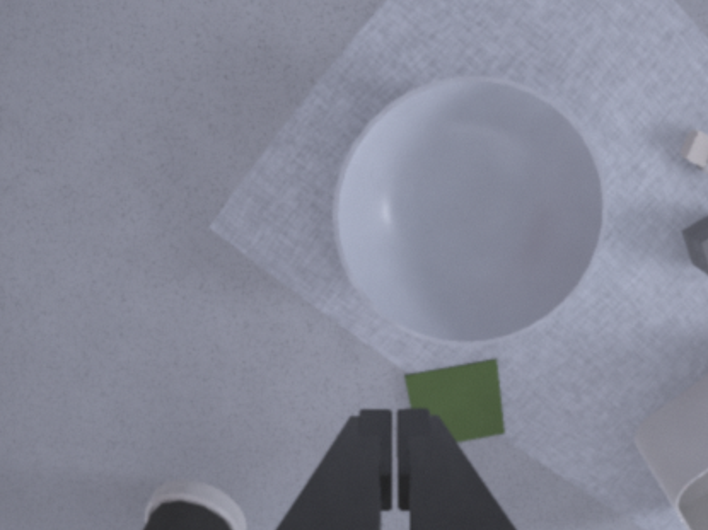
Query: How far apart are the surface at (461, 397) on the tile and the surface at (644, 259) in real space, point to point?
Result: 17 cm
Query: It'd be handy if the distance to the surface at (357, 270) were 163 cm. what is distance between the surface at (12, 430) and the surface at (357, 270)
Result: 37 cm
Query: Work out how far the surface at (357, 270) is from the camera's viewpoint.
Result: 33 cm
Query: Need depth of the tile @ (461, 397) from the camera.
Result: 40 cm
